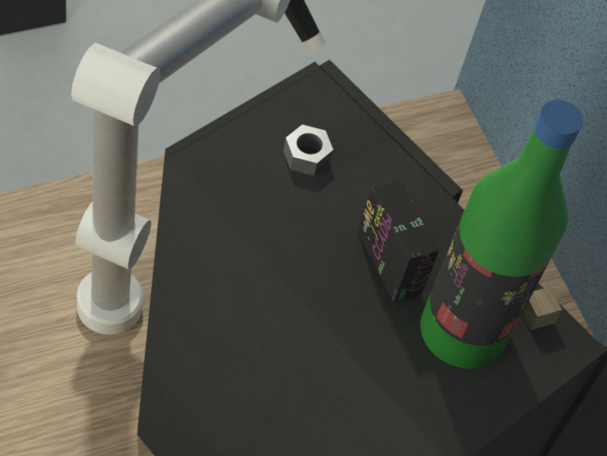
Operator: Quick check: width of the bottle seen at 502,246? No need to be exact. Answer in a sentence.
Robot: I'd estimate 7 centimetres.
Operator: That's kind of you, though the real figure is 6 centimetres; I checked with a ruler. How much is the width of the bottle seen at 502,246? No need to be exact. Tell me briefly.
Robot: 6 centimetres wide.
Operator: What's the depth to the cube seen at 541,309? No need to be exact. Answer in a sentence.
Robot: It's 102 centimetres away.
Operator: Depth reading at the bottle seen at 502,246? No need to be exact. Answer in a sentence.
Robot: The depth is 89 centimetres.
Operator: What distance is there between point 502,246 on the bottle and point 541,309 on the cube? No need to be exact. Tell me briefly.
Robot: 15 centimetres
